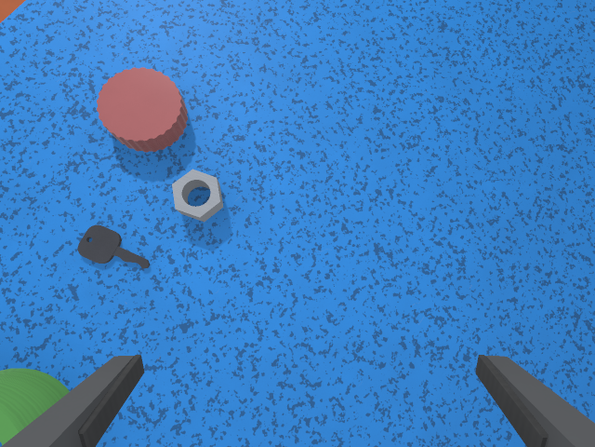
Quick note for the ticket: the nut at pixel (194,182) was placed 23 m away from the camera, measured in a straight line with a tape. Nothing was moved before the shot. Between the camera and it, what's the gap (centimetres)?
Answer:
That 23 m doesn't fit this picture. I'd estimate 23.2 centimeters.
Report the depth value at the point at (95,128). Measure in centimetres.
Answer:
roughly 24.3 centimeters
